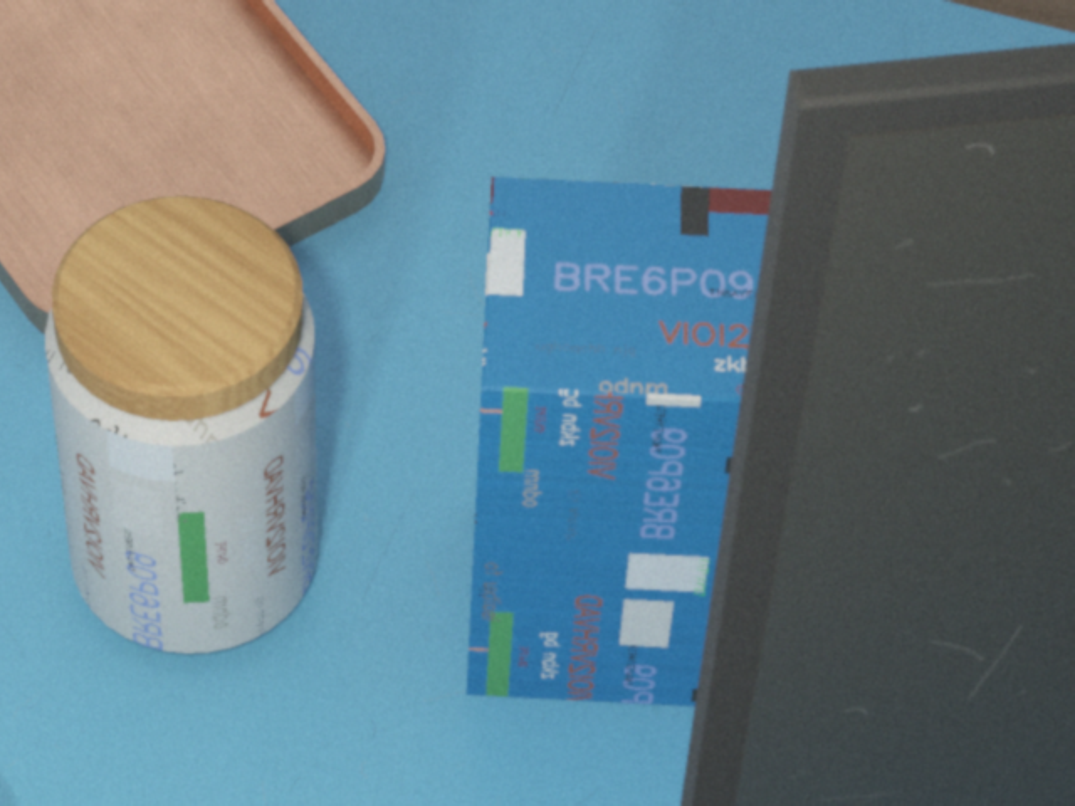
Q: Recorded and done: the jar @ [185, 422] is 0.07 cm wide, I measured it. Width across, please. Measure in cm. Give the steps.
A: 0.07 cm can't be right, so I'll go by the picture.
Depth ≈ 98.0 cm
Edge pixels: (55, 429), (315, 420)
Apparent span = √((315 - 55)² + (429 - 420)²) = 260 px
Focal length ≈ 3660 px
True span = depth × apparent span / focal length = 98.0 × 260 / 3660 = 7.0 cm
